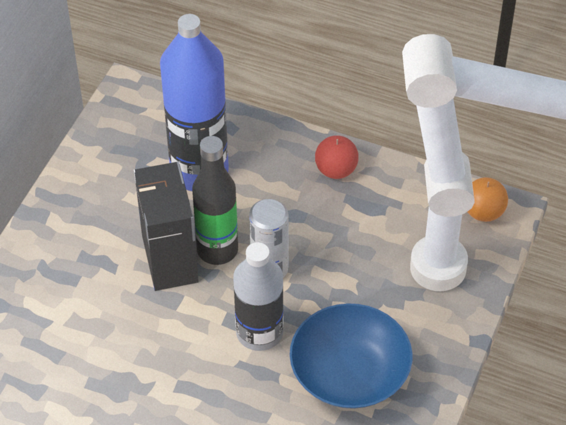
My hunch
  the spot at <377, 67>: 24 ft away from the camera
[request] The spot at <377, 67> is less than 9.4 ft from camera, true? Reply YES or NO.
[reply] NO
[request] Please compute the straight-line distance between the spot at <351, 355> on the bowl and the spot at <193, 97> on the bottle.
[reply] approximately 1.4 ft
